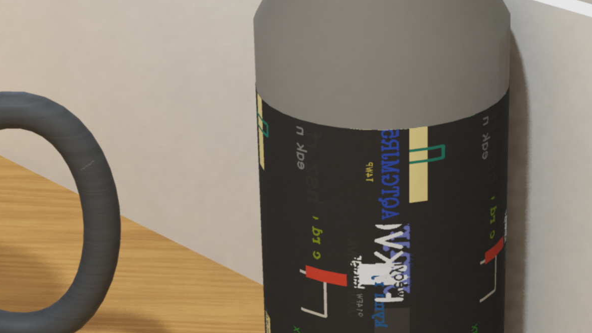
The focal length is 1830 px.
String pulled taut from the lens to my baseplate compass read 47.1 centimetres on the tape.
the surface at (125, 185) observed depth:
62 centimetres.
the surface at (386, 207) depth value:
43.7 centimetres.
